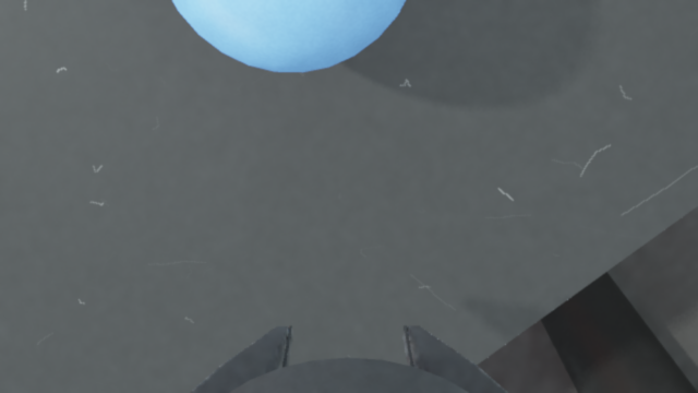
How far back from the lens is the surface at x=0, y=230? about 18.1 centimeters
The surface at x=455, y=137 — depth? about 17.2 centimeters
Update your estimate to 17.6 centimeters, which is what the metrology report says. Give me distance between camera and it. 17.6 centimeters
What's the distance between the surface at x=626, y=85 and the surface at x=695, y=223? about 54.8 centimeters
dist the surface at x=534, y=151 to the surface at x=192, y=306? about 13.4 centimeters
